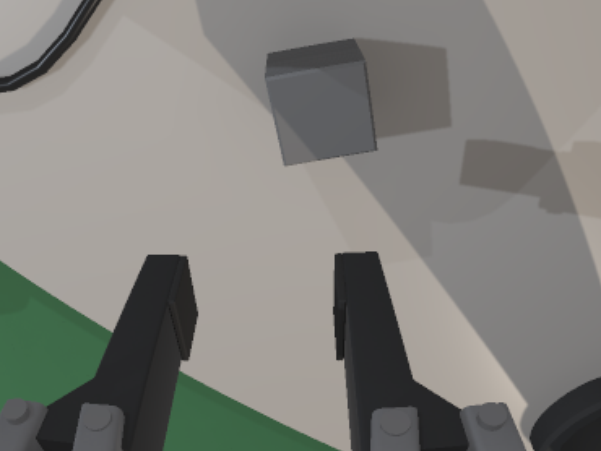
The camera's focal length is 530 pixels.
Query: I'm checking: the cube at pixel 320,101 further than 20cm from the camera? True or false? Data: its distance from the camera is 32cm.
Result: True
